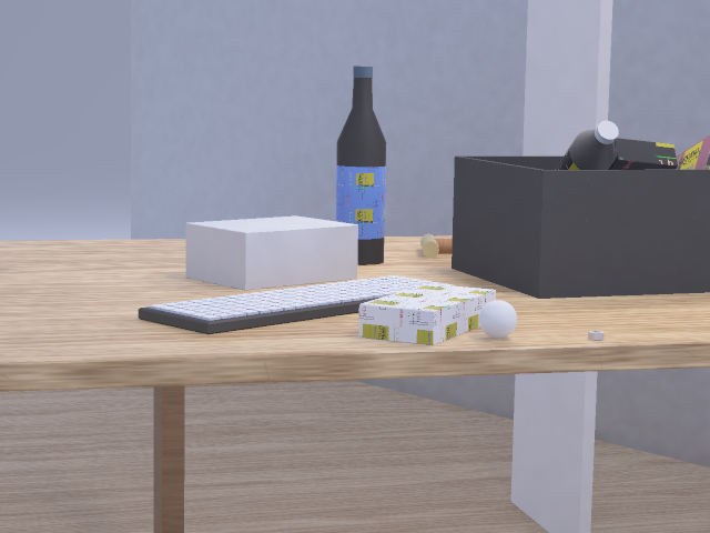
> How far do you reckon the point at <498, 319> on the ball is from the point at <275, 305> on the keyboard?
28 cm.
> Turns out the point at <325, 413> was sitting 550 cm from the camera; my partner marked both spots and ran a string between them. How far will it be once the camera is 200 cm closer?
350 cm.
